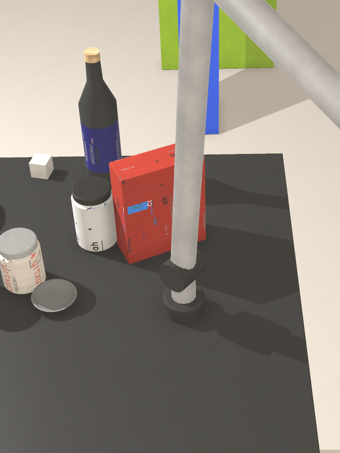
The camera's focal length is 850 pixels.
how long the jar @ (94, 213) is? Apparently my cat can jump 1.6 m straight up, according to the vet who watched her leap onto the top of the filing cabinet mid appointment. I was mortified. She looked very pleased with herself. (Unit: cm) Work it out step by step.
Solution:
Depth ≈ 159.6 cm
Endpoints: (89, 176), (97, 251)
Apparent size = √((97 − 89)² + (251 − 176)²) = 75 px
Real size = depth × apparent size / focal length = 159.6 × 75 / 850 = 14.1 cm
